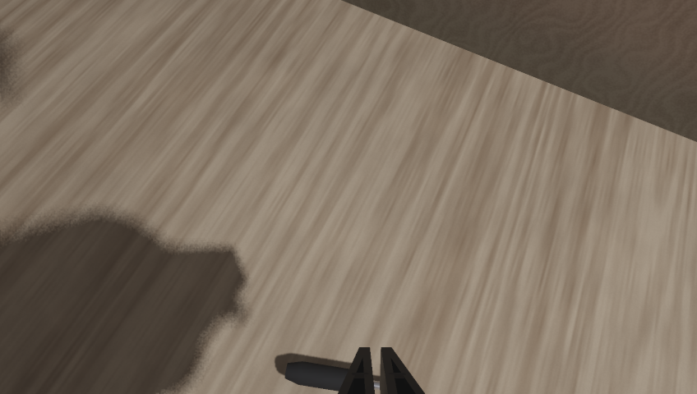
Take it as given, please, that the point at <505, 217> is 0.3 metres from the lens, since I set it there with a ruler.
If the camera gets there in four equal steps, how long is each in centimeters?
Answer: 7.5 cm
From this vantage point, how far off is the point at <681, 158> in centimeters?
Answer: 33.8 cm
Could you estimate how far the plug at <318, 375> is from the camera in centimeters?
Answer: 23.5 cm
